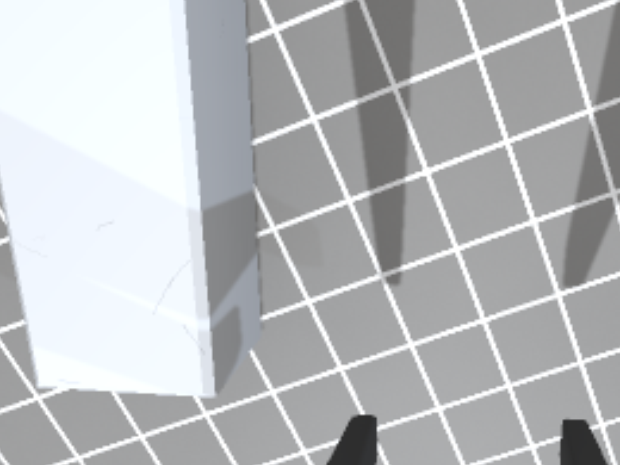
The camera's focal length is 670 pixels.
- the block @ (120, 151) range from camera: 11.1 cm
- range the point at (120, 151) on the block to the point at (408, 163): 5 cm
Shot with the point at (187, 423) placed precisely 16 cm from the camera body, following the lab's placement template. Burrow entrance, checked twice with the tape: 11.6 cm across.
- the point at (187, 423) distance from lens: 16 cm
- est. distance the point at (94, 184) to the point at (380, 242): 5.3 cm
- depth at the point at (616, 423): 13.7 cm
